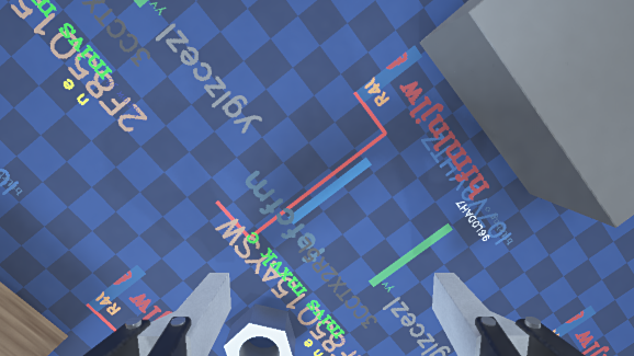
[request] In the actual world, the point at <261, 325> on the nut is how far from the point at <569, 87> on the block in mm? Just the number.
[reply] 168
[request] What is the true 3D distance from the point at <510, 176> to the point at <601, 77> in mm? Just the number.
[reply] 70
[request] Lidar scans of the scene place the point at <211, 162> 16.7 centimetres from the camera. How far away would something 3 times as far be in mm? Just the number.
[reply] 501
